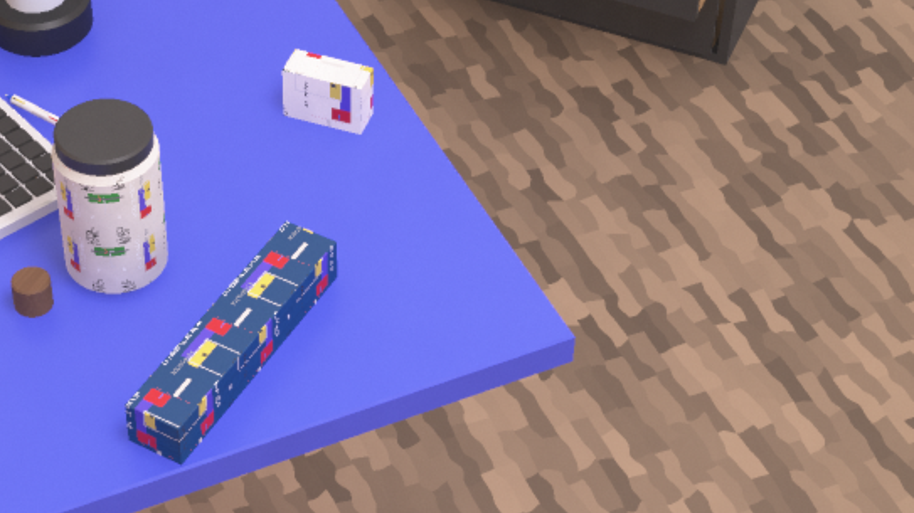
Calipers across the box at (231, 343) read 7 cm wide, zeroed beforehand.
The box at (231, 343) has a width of 7 cm.
